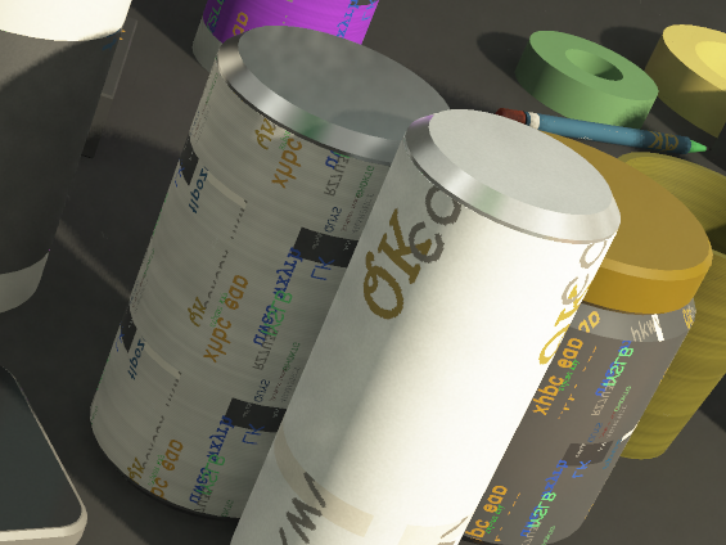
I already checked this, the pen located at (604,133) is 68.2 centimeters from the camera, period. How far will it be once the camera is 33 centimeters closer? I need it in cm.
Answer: 35.2 centimeters.
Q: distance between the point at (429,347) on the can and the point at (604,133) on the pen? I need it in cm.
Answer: 38.2 centimeters.
